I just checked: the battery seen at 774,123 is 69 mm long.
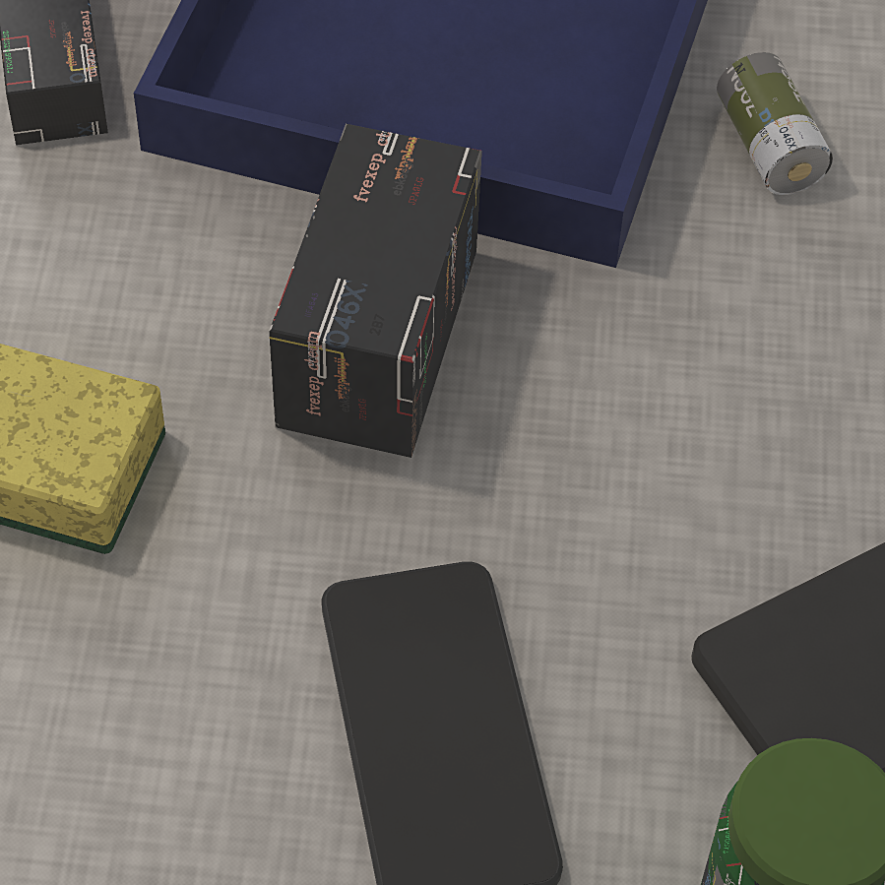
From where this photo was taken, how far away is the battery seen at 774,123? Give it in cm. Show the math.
True span ≈ 6.9 cm (from the question)
Endpoints: (738, 59), (808, 187)
Apparent span = √((808 - 738)² + (187 - 59)²) = 146 px
Focal length ≈ 2340 px
Depth = focal length · true span / apparent span = 2340 · 6.9 / 146 = 110.6 cm
